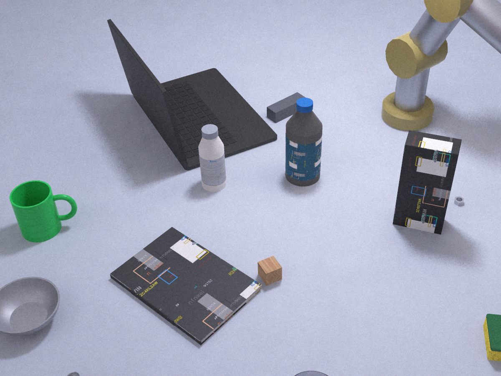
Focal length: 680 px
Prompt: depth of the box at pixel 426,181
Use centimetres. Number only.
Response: 115

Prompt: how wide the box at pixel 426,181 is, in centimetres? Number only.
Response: 9

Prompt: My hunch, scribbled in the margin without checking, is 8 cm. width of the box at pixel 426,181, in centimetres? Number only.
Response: 9

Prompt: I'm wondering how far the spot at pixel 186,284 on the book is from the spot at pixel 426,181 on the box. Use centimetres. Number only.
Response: 44

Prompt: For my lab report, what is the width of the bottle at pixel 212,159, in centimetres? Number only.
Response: 5

